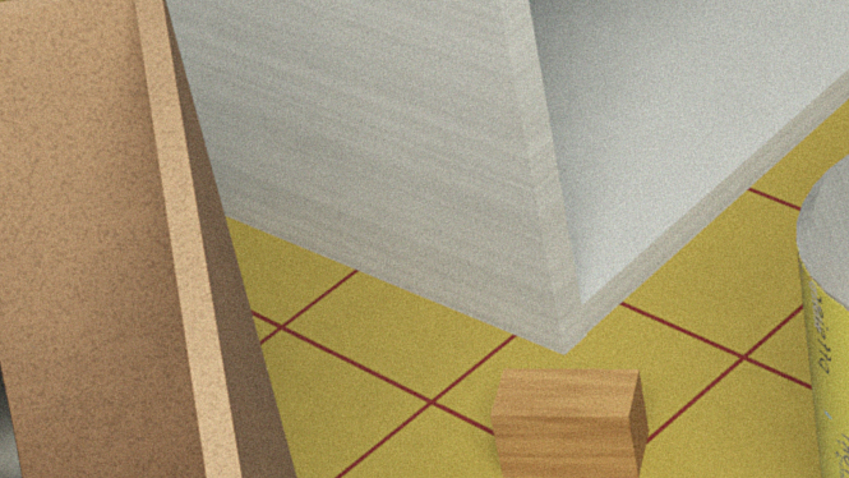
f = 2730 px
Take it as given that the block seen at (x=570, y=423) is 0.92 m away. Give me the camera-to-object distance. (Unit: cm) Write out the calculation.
Depth ≈ 92.0 cm (as stated)
Answer: 92.0 cm
